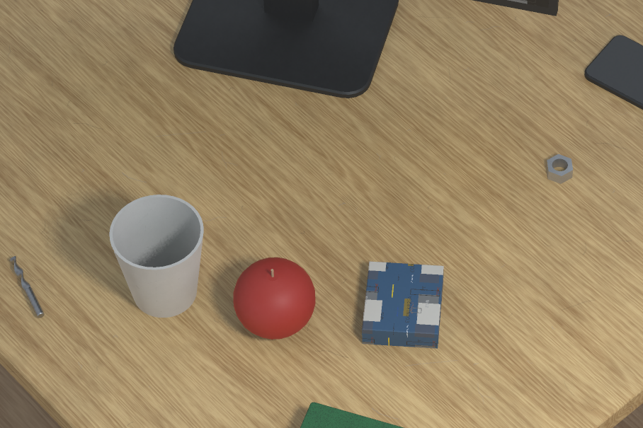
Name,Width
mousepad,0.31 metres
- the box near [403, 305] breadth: 0.07 metres.
